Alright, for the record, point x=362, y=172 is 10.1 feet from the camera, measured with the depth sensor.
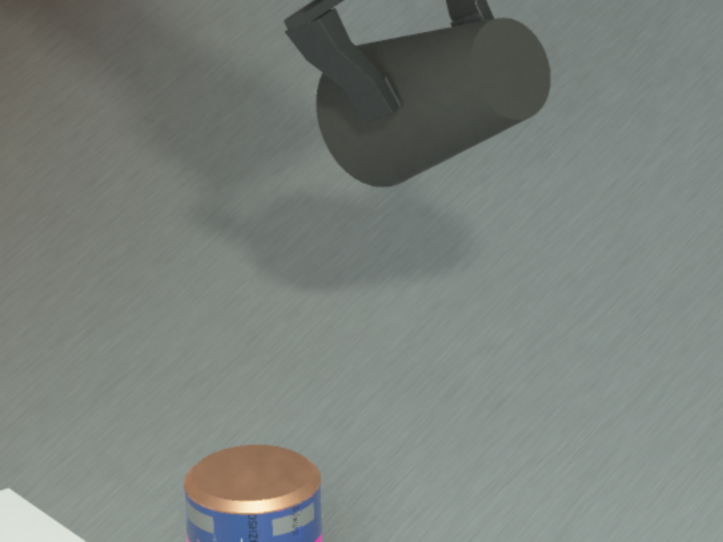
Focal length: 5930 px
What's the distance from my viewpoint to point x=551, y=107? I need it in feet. 11.5
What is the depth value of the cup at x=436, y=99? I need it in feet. 9.9
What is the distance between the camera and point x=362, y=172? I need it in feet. 10.1
